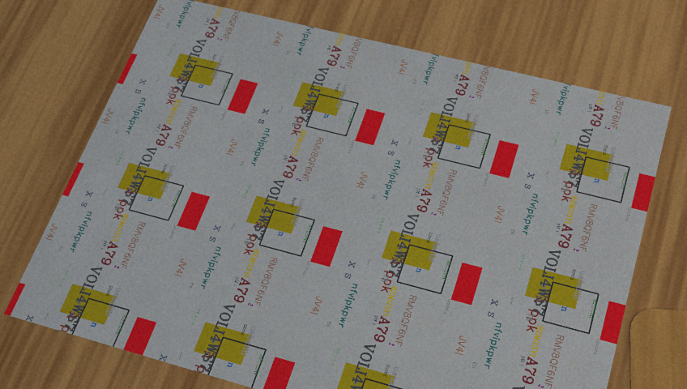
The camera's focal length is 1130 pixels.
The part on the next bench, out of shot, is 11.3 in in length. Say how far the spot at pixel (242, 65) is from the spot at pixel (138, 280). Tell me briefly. About 5.5 in, straight-line.
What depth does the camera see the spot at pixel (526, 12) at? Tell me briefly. The spot at pixel (526, 12) sits about 25.1 in away.
